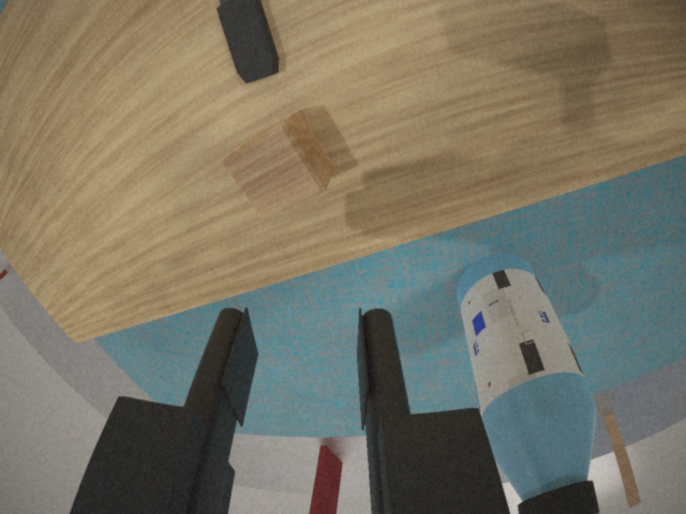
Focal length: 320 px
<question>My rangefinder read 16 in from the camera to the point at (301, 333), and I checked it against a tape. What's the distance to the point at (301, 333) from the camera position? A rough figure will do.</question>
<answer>16 in</answer>
